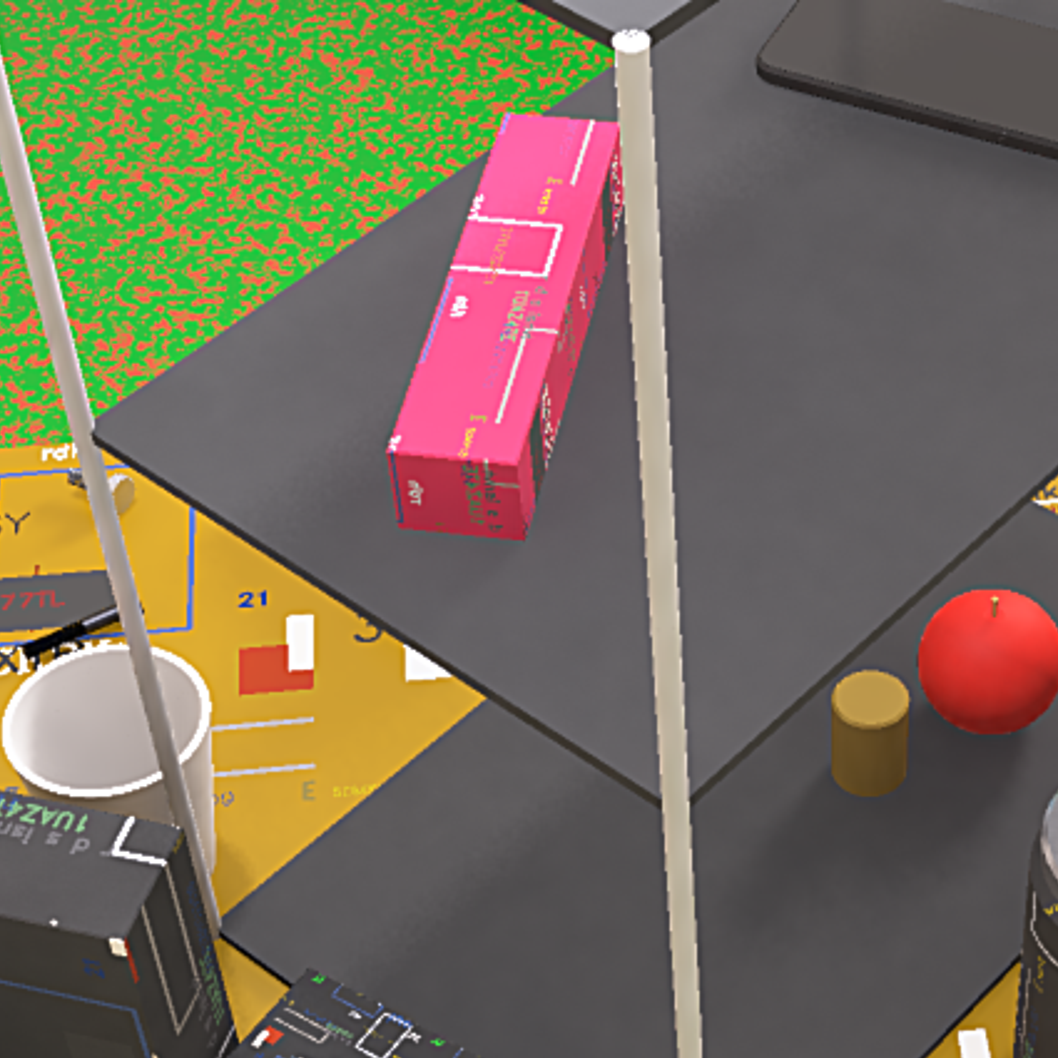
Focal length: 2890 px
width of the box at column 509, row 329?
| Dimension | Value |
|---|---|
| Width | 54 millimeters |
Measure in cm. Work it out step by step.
True span ≈ 5.4 cm (given)
No estimate is needed, so the answer is 5.4 cm.
